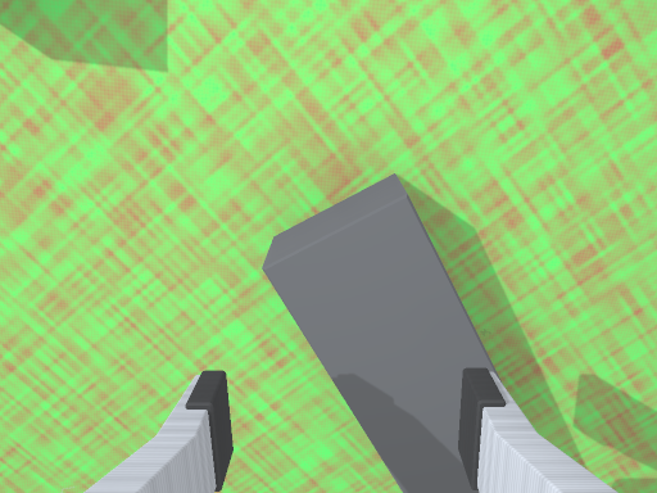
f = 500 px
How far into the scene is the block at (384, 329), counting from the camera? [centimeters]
16.8 centimeters.

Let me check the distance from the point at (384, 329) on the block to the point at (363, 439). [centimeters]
8.4 centimeters.

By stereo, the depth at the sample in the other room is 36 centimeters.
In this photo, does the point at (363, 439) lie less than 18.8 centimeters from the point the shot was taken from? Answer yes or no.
No.

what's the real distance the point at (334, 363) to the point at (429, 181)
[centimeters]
7.6 centimeters.

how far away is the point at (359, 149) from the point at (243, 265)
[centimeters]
6.5 centimeters.

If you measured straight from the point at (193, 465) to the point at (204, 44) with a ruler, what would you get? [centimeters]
13.5 centimeters.

